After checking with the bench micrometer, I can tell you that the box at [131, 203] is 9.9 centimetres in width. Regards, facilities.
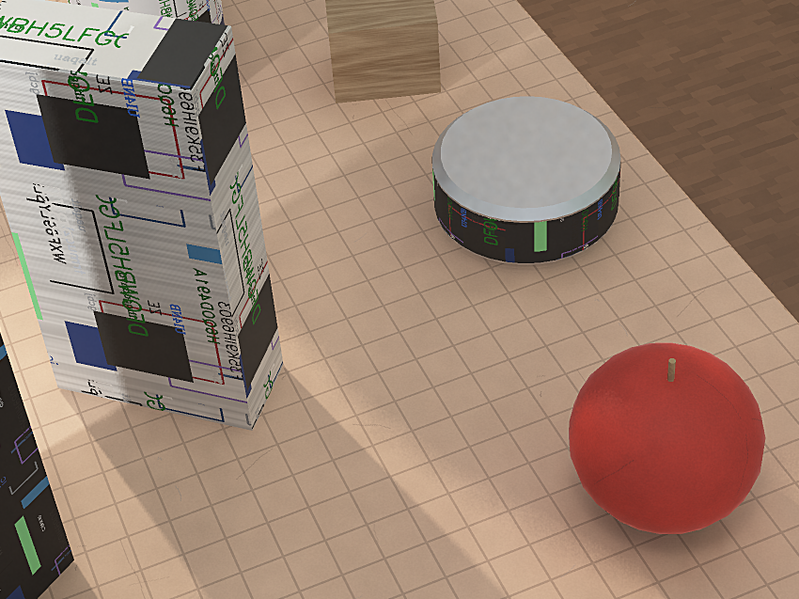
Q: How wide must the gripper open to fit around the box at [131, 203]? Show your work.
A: Physical size ≈ 9.9 cm (your figure)
Answer: 9.9 cm
